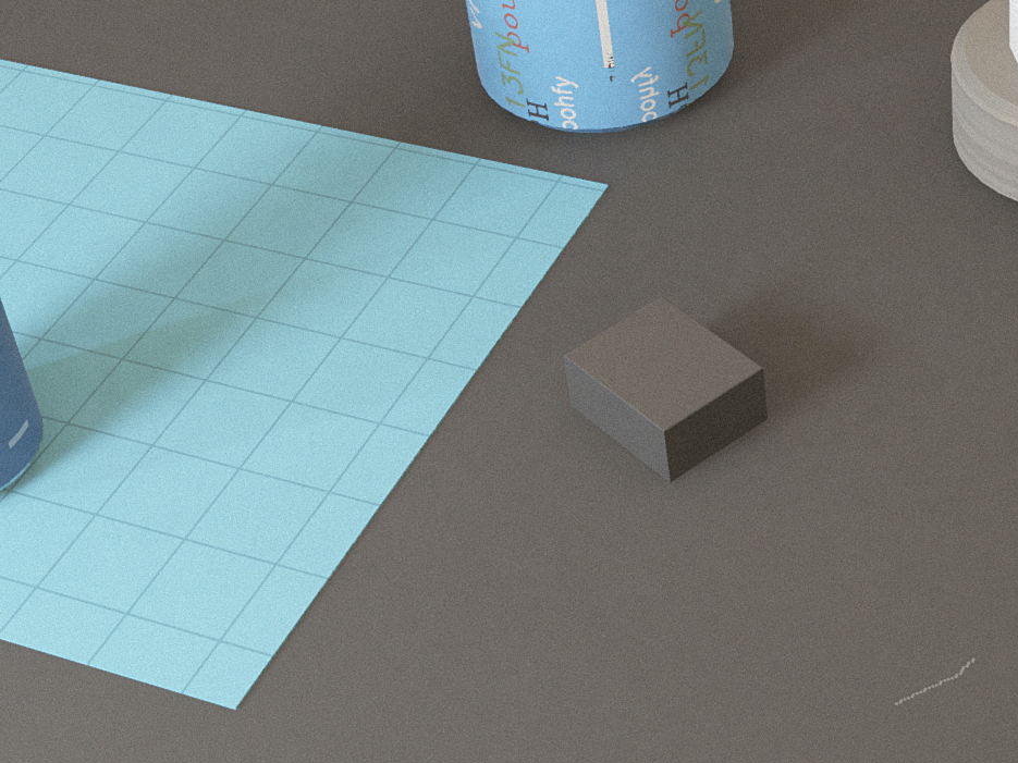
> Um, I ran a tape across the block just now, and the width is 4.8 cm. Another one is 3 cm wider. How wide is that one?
It works out to 7.8 cm.
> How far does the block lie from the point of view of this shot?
The depth is 69.2 cm.
